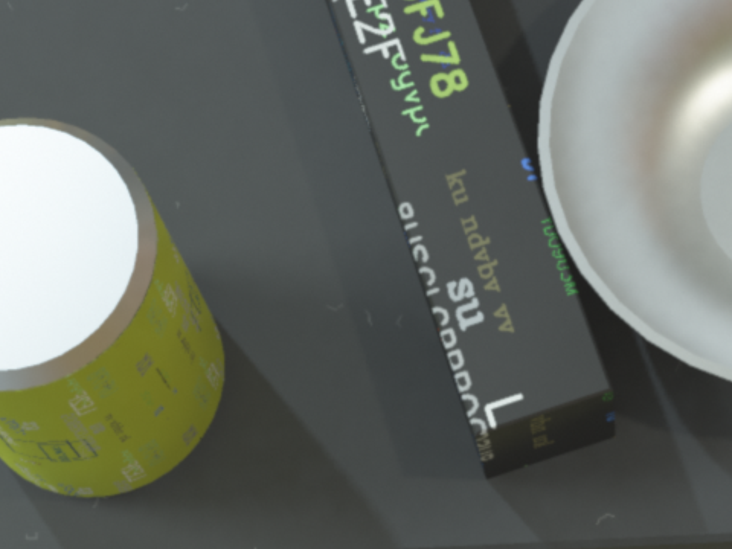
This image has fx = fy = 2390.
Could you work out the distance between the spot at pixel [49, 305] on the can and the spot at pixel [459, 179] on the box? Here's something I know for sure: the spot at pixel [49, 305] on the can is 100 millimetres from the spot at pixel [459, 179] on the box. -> 100 millimetres.
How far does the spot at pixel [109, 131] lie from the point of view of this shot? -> 564 millimetres.
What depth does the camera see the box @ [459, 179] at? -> 512 millimetres.
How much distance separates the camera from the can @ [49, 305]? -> 459 millimetres.
